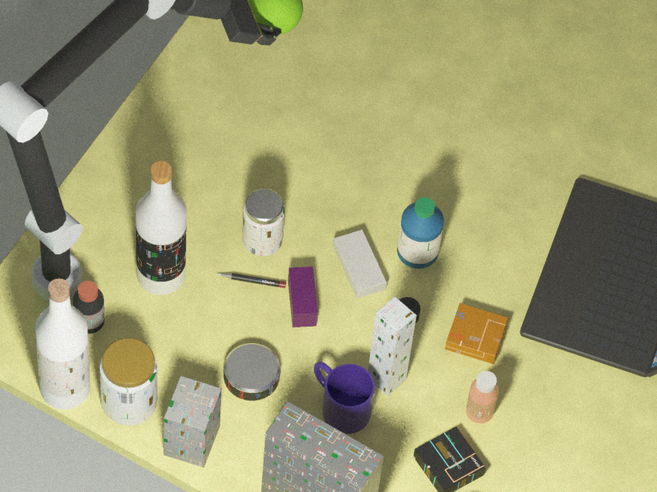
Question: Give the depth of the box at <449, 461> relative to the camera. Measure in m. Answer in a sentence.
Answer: Relative to the camera, the box at <449, 461> sits at a depth of 4.08 meters.

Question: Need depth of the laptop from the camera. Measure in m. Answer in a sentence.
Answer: The camera sees the laptop at a depth of 4.27 meters.

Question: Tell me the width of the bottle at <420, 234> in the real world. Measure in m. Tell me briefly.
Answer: For the bottle at <420, 234>, the width is 0.06 meters.

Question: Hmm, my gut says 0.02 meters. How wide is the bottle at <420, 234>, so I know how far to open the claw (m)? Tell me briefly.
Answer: The true width of the bottle at <420, 234> is 0.06 meters.

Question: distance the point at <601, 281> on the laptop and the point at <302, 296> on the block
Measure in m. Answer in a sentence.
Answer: The Euclidean distance from the point at <601, 281> on the laptop to the point at <302, 296> on the block measures 0.47 meters.

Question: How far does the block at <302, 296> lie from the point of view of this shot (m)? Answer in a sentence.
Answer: The range from the camera to the block at <302, 296> is 4.21 meters.

